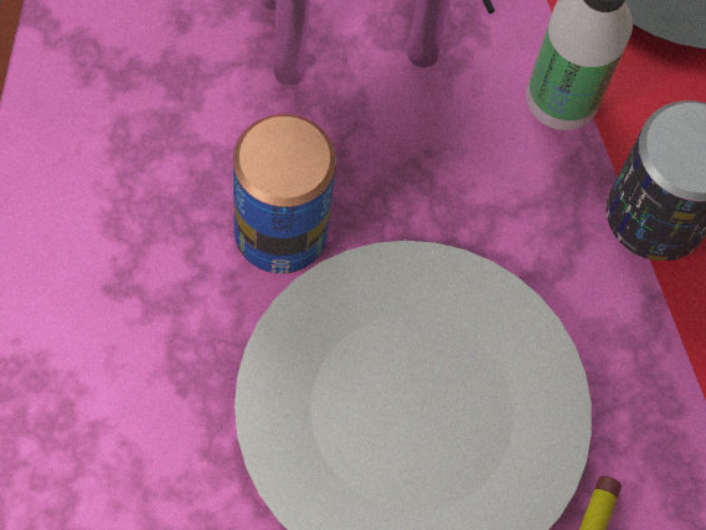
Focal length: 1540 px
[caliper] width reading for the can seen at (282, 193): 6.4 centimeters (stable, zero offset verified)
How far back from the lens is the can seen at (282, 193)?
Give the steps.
Physical size = 6.4 cm (your figure)
Endpoints: (233, 194), (331, 194)
Apparent size = 331 - 233 = 98 px
Distance from the camera = focal length · physical size / apparent size = 1540 · 6.4 / 98 = 100.6 cm
